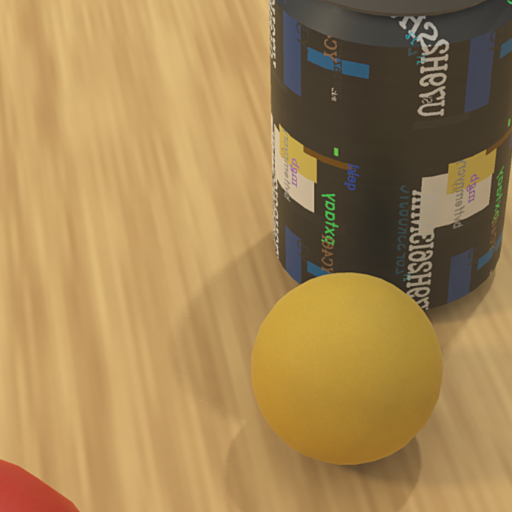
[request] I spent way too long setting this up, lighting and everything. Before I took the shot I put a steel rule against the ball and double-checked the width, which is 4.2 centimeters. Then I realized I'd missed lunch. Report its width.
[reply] 4.2 centimeters
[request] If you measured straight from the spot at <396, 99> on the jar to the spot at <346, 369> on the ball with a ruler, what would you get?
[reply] Approx. 6.3 centimeters
